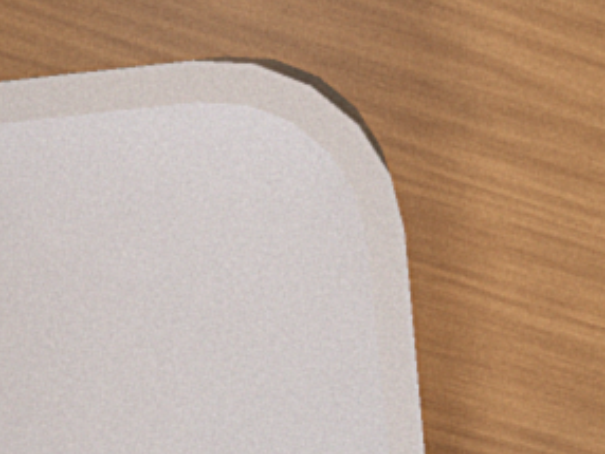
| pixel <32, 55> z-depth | 15 cm |
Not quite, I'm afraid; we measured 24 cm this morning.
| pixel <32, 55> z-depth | 24 cm |
